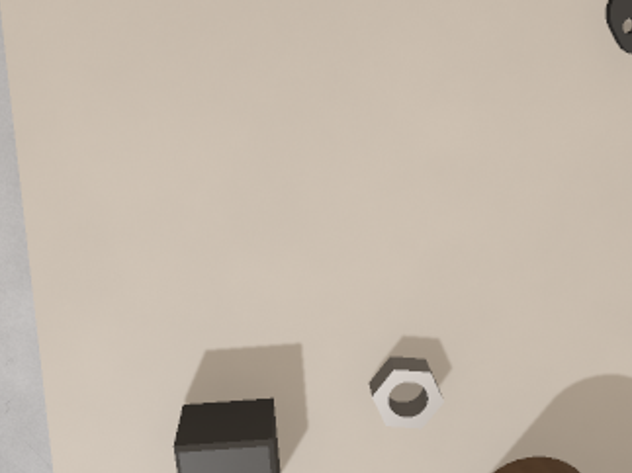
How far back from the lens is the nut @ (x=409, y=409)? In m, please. roughly 0.27 m
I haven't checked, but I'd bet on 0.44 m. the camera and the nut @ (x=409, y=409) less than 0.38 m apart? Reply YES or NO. YES
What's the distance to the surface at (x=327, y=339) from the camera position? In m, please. roughly 0.27 m
